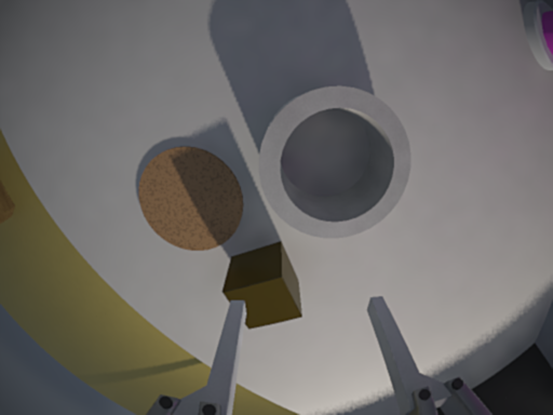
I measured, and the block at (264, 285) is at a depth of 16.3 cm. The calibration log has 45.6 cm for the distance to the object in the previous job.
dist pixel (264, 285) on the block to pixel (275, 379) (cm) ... 24.1
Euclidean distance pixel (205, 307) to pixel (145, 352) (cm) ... 192.6
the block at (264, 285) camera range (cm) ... 16.3
